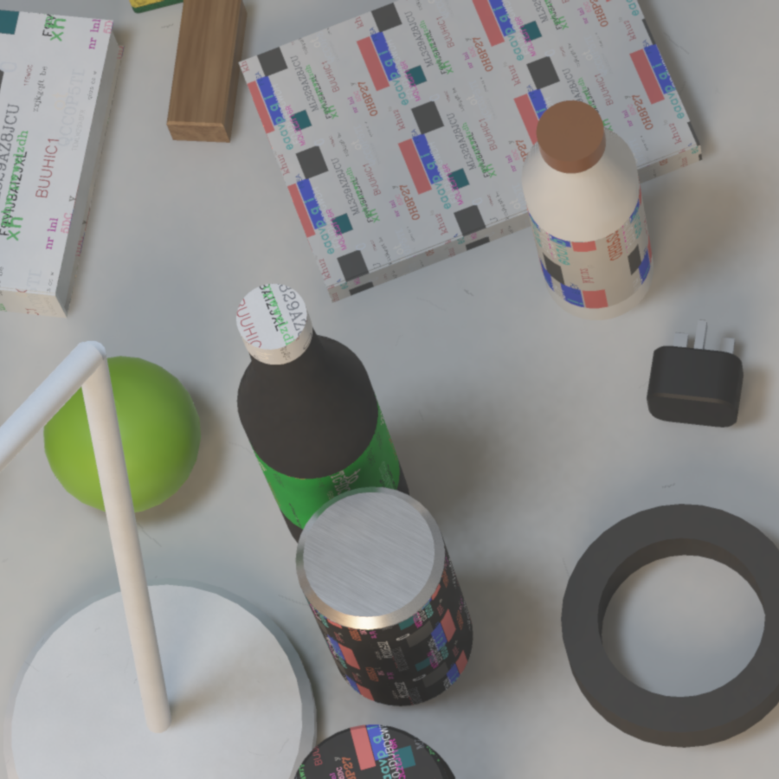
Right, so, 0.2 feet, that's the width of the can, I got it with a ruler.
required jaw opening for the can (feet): 0.2
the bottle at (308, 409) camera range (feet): 5.6
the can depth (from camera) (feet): 5.6
